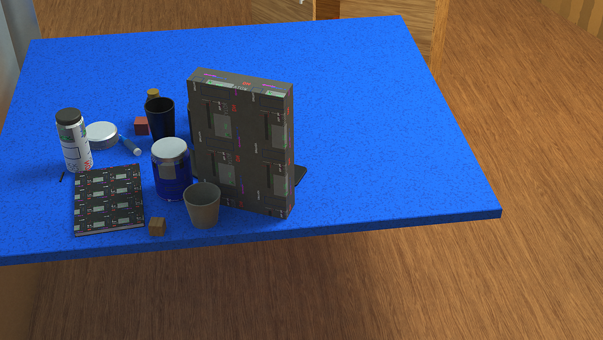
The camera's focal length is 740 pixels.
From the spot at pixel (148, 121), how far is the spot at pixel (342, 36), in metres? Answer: Roughly 0.76 metres.
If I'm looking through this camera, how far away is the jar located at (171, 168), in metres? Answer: Roughly 1.61 metres.
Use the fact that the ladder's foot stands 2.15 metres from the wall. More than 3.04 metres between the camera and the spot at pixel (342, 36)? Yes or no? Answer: No.
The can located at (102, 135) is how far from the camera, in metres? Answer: Roughly 1.82 metres.
